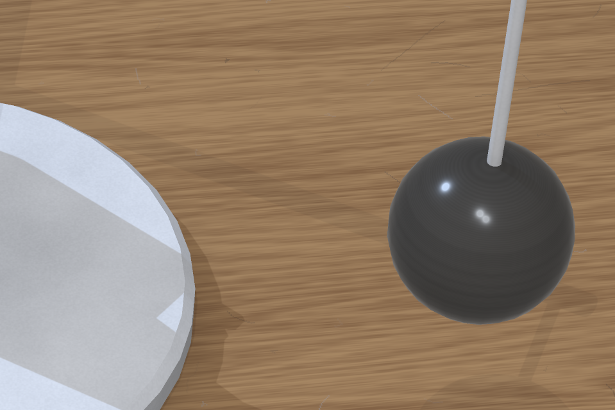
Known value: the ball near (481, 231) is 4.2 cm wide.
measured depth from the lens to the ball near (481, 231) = 66.4 cm
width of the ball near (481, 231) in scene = 4.2 cm
